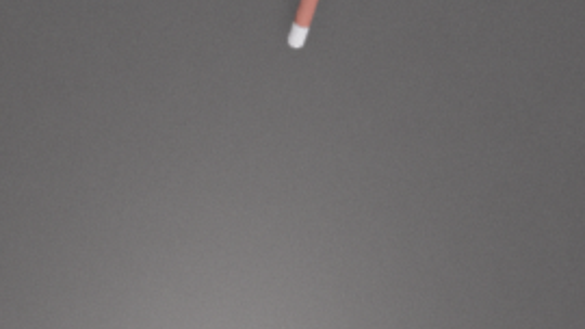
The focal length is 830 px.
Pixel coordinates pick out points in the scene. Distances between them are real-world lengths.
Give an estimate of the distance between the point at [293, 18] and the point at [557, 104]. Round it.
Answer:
0.15 m
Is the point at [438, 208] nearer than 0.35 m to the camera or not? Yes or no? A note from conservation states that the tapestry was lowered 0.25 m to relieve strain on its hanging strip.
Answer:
No
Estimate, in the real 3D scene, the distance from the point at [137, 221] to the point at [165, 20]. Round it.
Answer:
0.14 m
